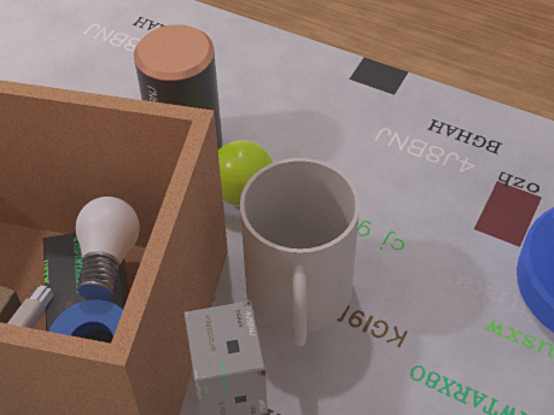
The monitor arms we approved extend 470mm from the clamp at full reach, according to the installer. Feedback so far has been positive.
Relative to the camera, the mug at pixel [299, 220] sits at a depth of 723mm.
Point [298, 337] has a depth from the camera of 633mm.
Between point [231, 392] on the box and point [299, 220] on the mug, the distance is 260mm.
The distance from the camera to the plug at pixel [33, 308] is 638mm.
